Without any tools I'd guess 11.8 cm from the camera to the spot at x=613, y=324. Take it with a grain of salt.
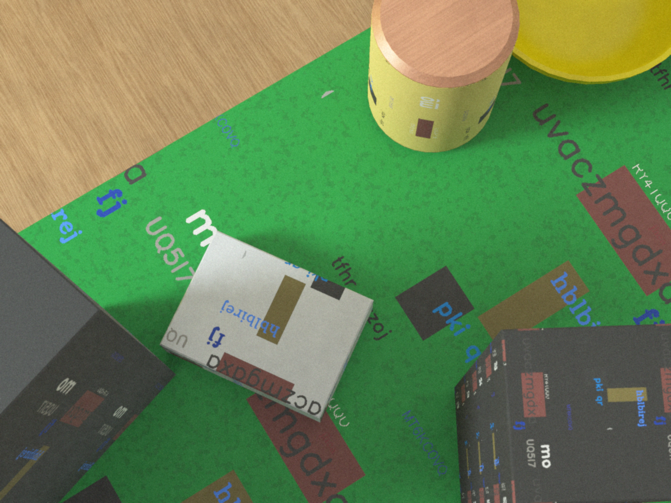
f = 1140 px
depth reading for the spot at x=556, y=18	68 cm
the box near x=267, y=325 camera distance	61.5 cm
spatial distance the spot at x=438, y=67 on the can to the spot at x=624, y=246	17.1 cm
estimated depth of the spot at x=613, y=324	64.1 cm
